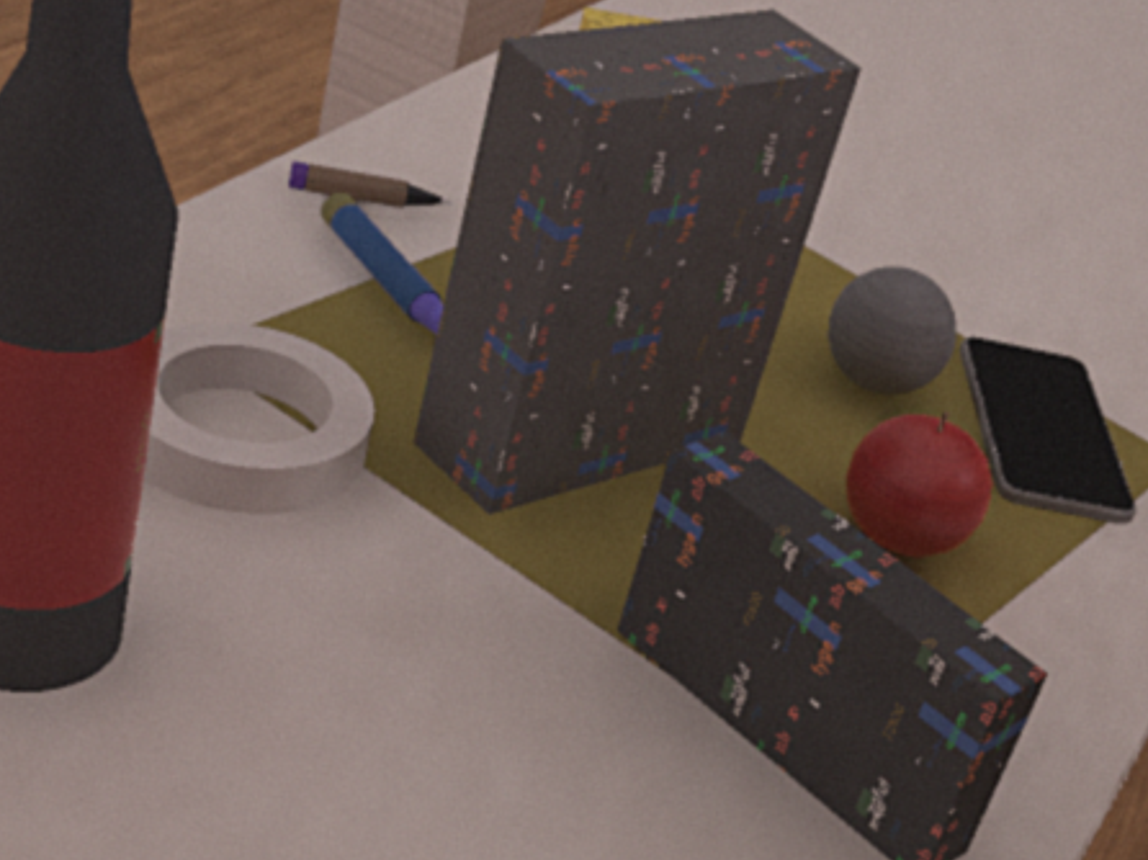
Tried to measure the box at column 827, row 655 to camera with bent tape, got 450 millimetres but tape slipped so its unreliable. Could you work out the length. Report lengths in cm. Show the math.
Distance from the camera ≈ 85.1 cm
Opposite edges: (650, 528), (996, 788)
Size in pixels = sqrt((996 - 650)^2 + (788 - 528)^2) = 433 px
Focal length ≈ 2160 px
Actual size = distance from the camera * size in pixels / focal length = 85.1 * 433 / 2160 = 17.1 cm
